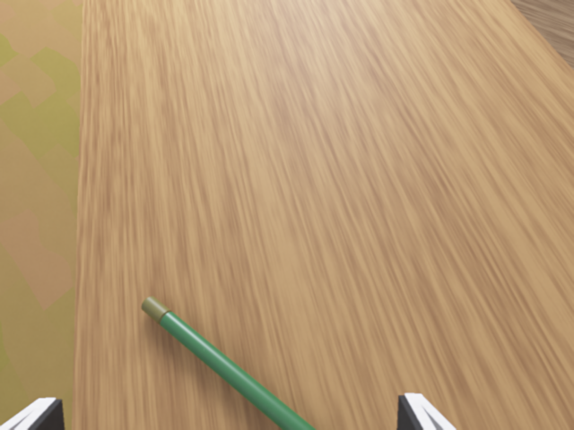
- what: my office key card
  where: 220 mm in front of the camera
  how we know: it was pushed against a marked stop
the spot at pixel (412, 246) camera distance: 158 mm
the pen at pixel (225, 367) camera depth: 140 mm
